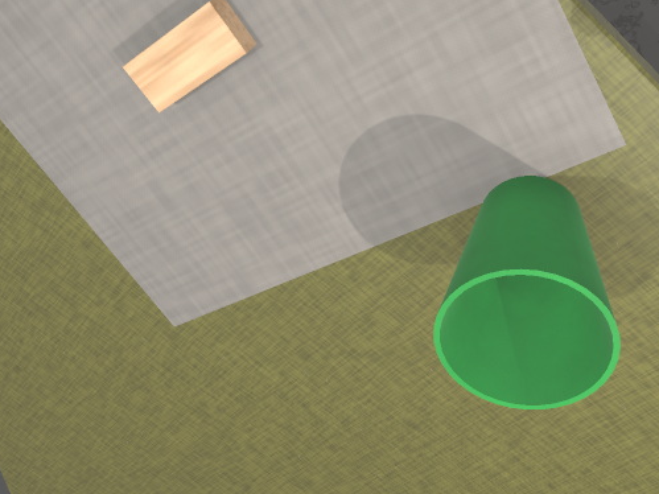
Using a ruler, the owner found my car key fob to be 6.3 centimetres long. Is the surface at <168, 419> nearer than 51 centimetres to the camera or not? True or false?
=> False.
